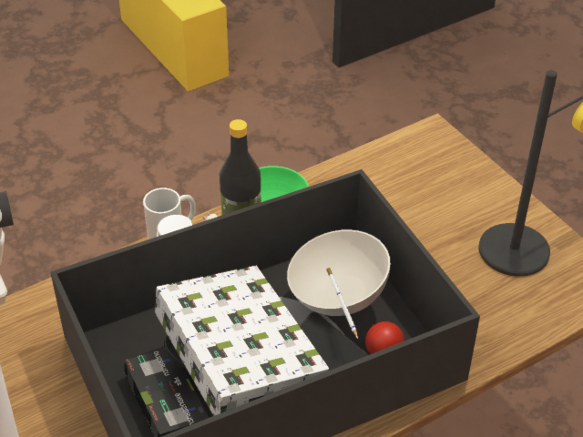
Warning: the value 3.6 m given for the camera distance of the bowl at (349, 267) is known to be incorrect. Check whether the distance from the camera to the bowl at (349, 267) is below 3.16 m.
Yes.
